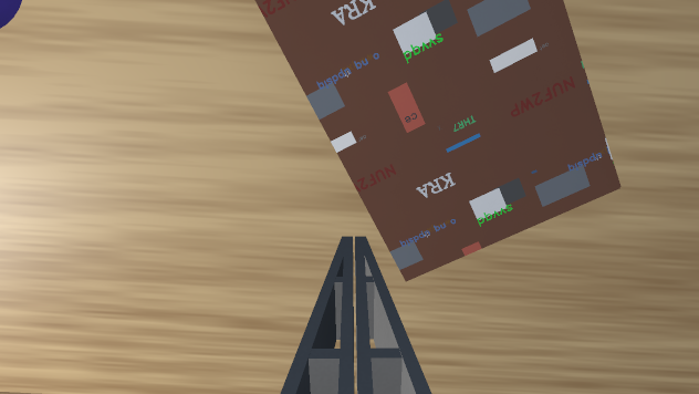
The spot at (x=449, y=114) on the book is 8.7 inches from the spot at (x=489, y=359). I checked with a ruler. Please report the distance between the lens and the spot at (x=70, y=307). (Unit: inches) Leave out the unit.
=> 13.1
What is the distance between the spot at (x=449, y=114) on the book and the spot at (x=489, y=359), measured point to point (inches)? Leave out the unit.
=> 8.7
